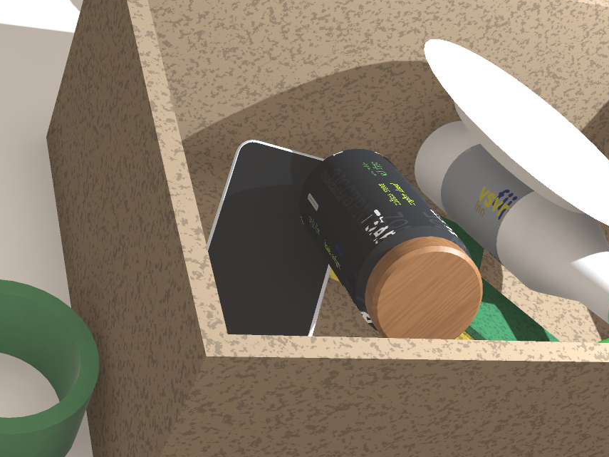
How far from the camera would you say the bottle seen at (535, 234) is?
73.7 cm
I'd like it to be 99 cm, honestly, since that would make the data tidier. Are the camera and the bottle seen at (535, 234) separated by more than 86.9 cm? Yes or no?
no
